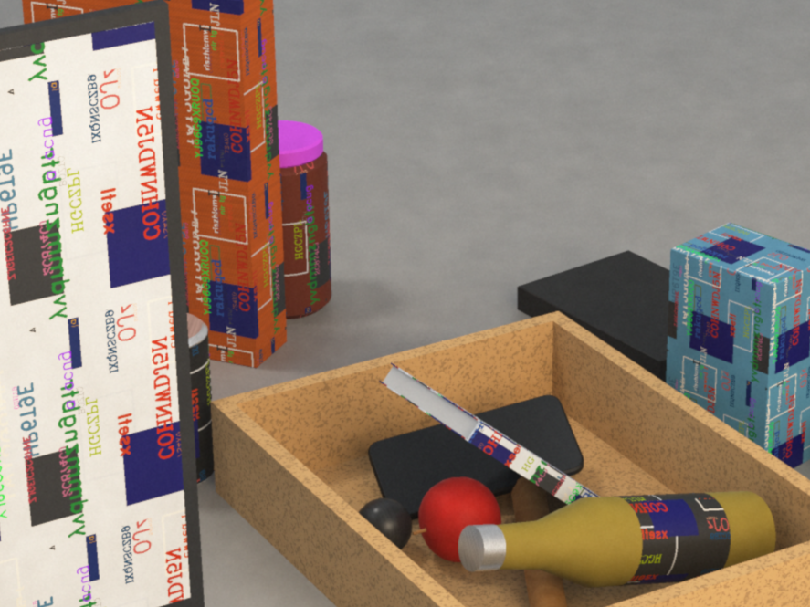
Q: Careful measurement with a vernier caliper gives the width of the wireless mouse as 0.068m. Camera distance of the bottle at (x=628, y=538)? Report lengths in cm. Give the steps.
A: True size ~ 5.9 cm
Edge pixels: (614, 495), (619, 585)
Size in pixels = sqrt((619 - 614)**2 + (585 - 495)**2) = 90 px
Focal length ~ 2590 px
Depth = focal length * true size / size in pixels = 2590 * 5.9 / 90 = 169.8 cm
